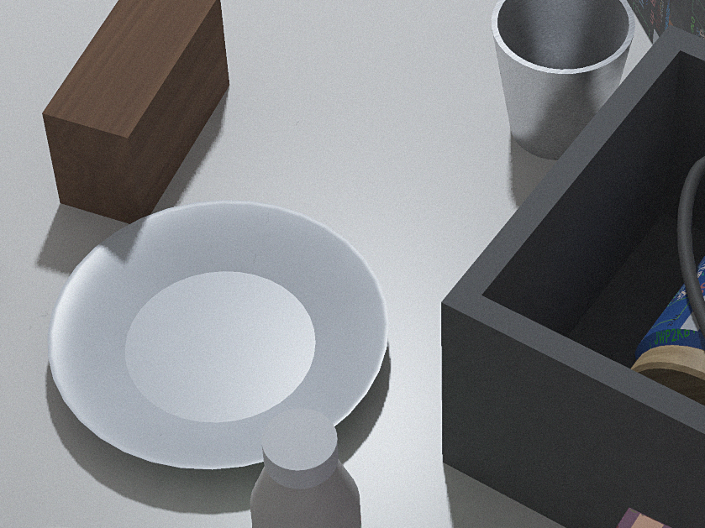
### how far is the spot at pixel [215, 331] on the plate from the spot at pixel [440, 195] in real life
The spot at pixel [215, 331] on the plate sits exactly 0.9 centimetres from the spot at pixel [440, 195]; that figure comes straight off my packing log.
About 14.3 centimetres, going by the photo. Is 0.9 centimetres a typo?

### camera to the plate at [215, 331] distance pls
I'd say 113 centimetres.

